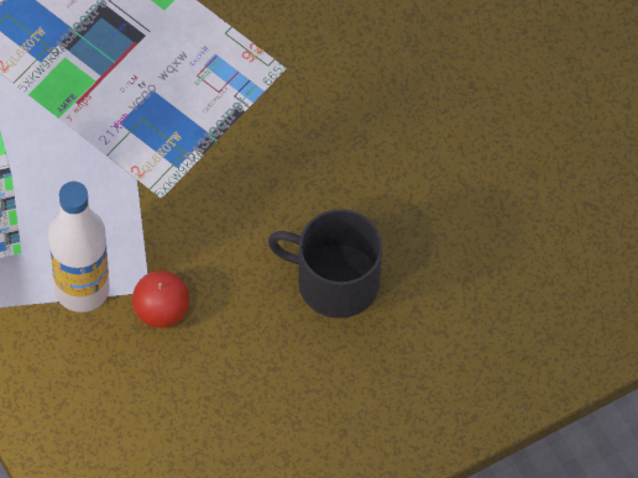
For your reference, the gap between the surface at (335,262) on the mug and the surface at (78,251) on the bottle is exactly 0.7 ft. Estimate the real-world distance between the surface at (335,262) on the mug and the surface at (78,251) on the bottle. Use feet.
0.7
